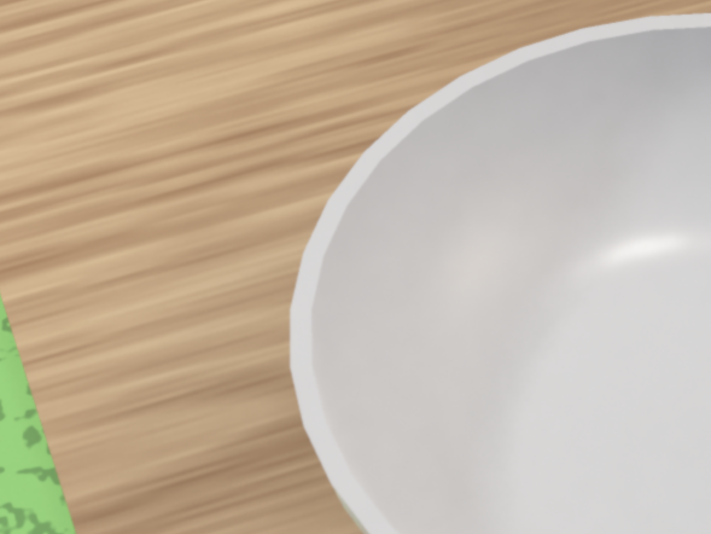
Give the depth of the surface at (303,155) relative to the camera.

17.4 in

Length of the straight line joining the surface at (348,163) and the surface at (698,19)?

2.6 in

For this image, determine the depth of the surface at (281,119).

17.6 in

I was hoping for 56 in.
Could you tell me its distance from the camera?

17.6 in

